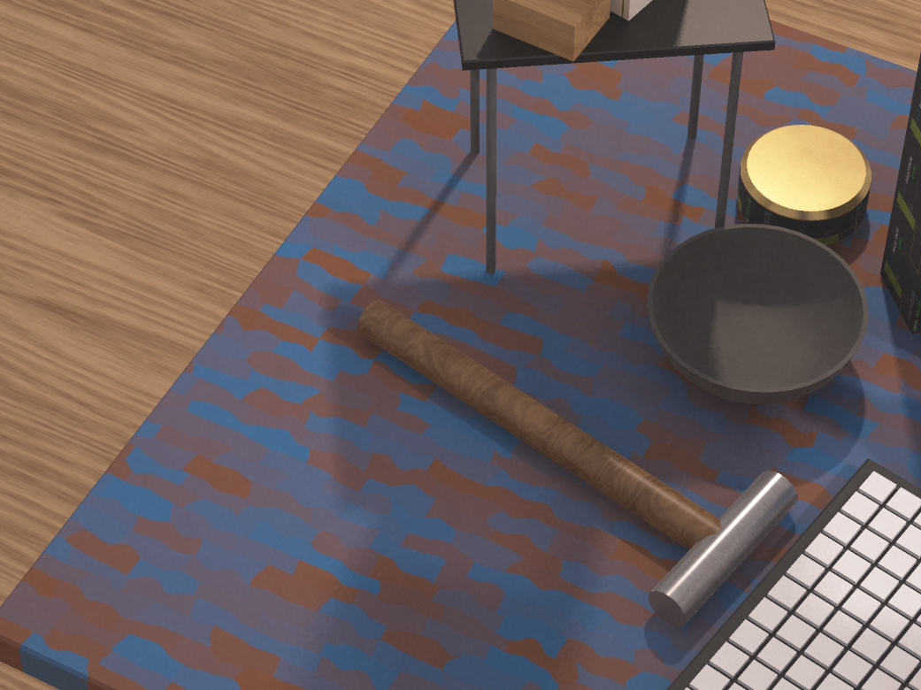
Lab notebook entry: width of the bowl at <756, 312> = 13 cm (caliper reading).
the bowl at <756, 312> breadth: 13 cm
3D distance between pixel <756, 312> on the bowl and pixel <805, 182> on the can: 9 cm
